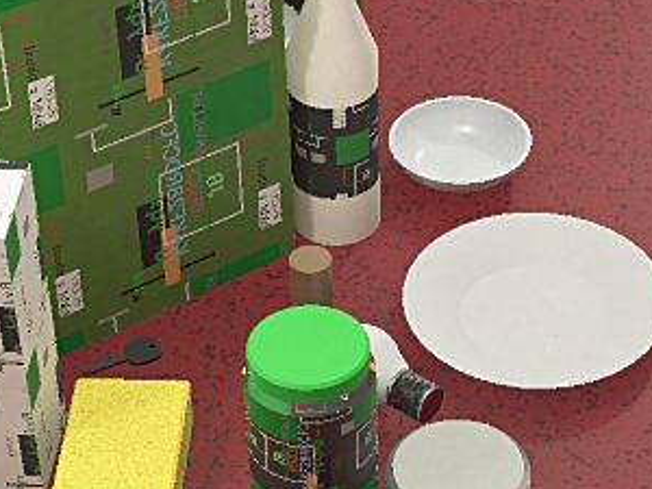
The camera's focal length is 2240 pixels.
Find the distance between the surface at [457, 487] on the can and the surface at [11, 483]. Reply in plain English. ~0.27 meters
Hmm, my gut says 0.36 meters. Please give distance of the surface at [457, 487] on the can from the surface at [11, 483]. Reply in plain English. roughly 0.27 meters
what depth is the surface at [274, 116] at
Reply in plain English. Roughly 1.44 meters.
